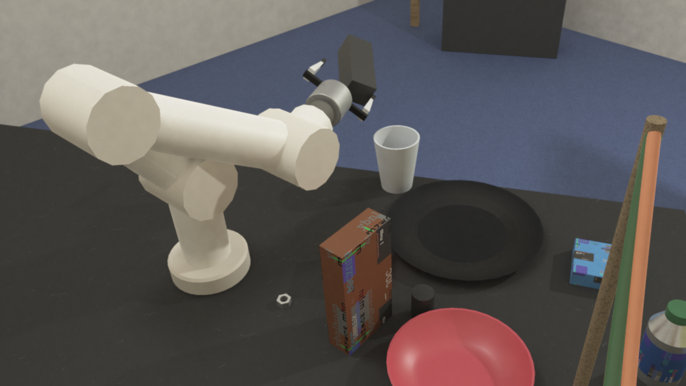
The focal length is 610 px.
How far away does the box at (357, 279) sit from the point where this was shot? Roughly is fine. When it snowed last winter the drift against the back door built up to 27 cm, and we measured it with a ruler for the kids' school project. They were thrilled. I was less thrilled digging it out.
The box at (357, 279) sits about 77 cm away.
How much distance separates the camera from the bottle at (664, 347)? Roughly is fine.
The camera is 72 cm from the bottle at (664, 347).
